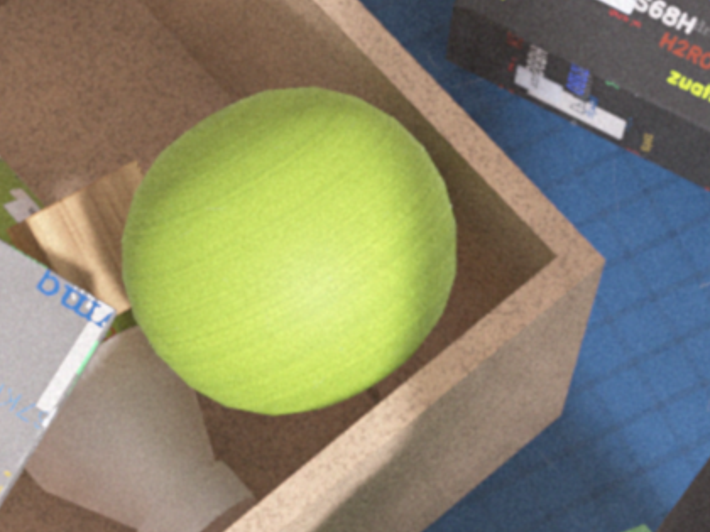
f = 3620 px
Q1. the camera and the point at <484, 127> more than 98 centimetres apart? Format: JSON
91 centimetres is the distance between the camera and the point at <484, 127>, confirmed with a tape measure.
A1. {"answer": false}

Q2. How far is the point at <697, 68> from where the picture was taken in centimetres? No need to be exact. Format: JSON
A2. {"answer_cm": 88}

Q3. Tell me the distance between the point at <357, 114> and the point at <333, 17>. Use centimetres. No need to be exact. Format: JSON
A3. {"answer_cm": 4}

